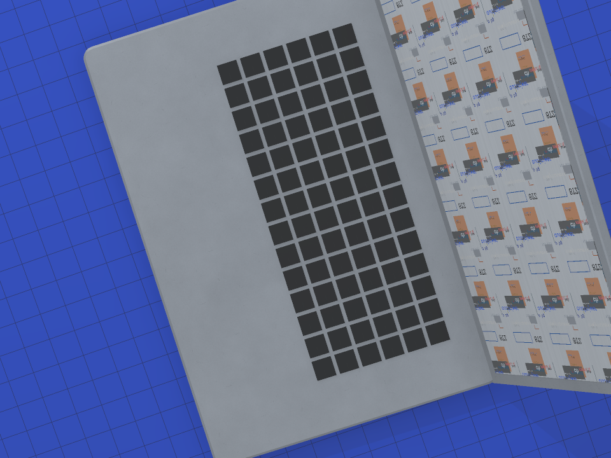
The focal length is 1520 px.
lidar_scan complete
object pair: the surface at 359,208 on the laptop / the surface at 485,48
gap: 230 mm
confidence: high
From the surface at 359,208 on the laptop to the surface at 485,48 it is 230 mm.
